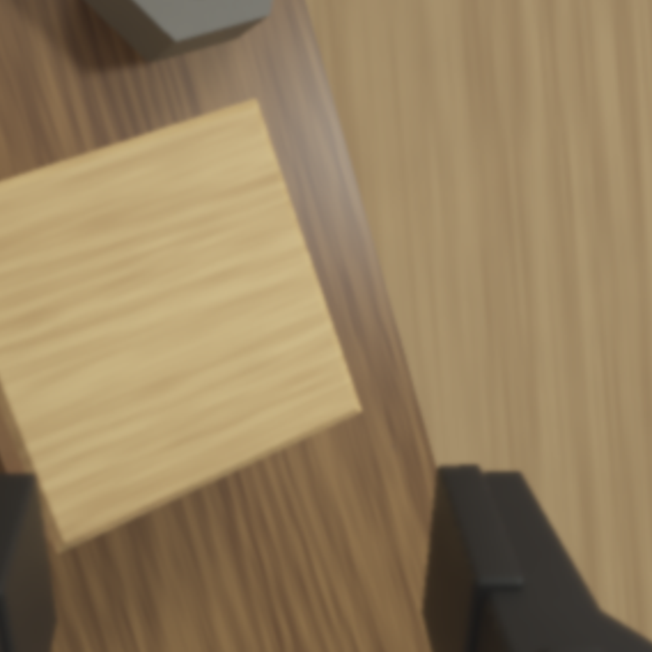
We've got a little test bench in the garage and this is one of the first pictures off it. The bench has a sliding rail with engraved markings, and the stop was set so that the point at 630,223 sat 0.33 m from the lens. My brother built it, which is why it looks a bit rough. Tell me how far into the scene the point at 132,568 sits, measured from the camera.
0.256 m

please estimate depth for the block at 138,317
0.184 m

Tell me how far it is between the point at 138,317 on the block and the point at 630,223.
0.203 m

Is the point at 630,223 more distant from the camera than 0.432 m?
no

